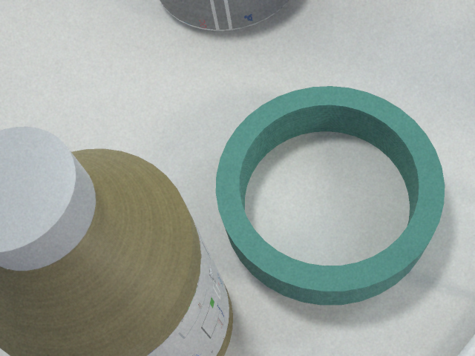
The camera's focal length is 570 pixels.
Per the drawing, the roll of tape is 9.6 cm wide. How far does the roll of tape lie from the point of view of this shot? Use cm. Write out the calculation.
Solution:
Actual size ~ 9.6 cm, as given
Endpoints: (226, 232), (437, 156)
Apparent size = sqrt((437 - 226)**2 + (232 - 156)**2) = 224 px
Depth = focal length * actual size / apparent size = 570 * 9.6 / 224 = 24.4 cm
